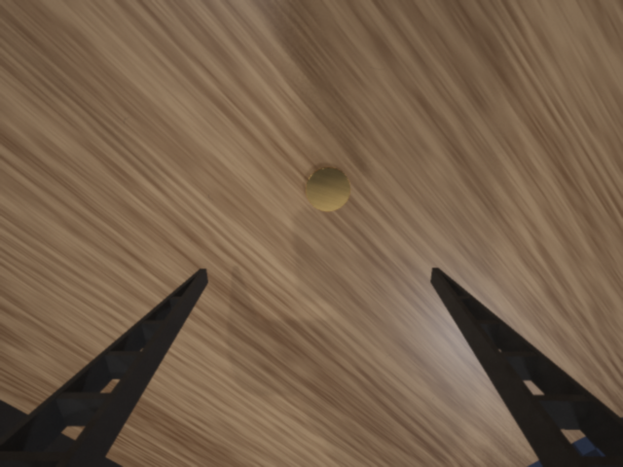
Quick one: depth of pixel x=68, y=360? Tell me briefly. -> Approximately 18.4 centimeters.
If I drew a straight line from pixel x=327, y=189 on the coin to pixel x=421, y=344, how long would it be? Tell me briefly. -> 10.4 centimeters or so.
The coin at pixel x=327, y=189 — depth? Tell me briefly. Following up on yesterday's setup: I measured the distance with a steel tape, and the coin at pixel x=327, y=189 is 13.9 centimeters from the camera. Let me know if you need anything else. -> 13.9 centimeters.
